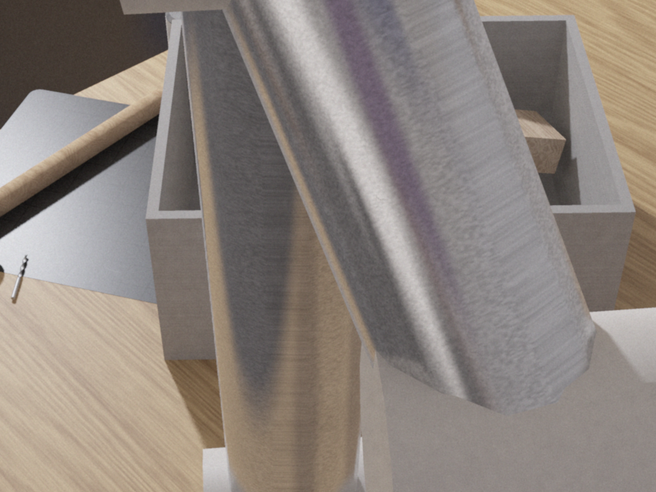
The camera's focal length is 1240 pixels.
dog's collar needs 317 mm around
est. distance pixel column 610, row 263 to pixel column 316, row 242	592 mm
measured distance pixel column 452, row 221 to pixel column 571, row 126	843 mm
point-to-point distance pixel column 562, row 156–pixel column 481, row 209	879 mm
